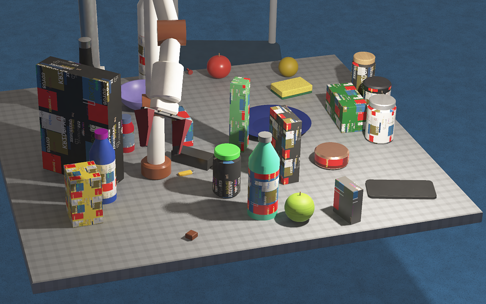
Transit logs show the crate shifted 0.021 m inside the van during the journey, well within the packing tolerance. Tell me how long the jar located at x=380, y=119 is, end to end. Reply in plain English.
Probably 0.13 m.

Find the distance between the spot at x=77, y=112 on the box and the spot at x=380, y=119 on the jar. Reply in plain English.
My estimate is 0.76 m.

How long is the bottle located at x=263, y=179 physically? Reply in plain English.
0.21 m or so.

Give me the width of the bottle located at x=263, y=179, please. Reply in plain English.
I'd say 0.07 m.

